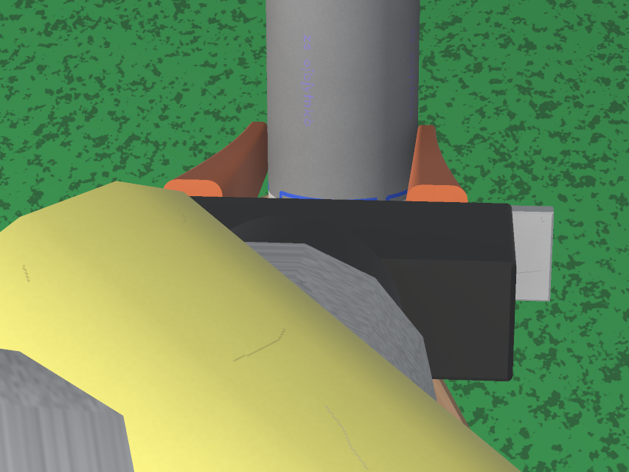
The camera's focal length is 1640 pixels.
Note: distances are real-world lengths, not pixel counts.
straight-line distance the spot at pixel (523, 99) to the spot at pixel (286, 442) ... 155 centimeters
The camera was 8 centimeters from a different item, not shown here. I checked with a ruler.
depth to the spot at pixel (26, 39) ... 182 centimeters
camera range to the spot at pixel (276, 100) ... 49 centimeters
